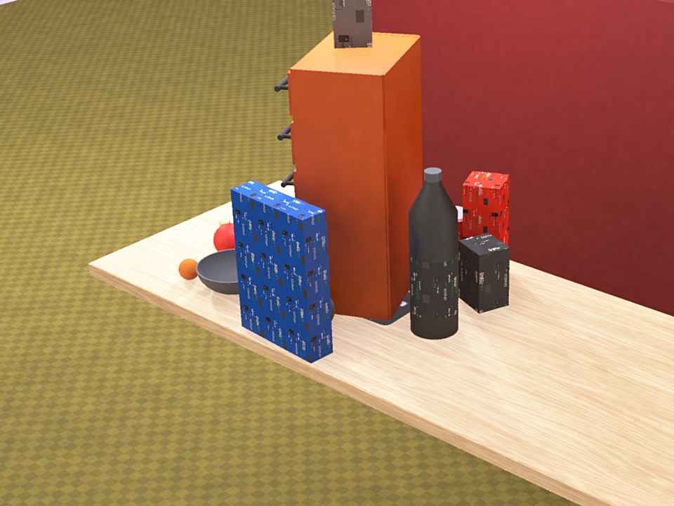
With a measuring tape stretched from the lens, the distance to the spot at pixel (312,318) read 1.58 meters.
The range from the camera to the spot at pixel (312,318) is 1.58 meters.
